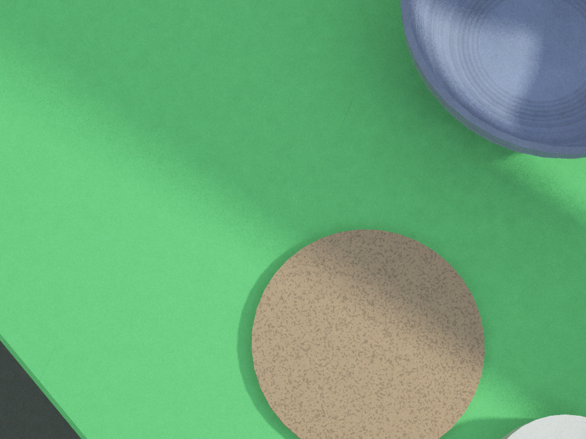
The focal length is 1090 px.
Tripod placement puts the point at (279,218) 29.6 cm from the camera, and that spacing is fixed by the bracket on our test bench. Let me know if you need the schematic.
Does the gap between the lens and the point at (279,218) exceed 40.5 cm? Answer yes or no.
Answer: No
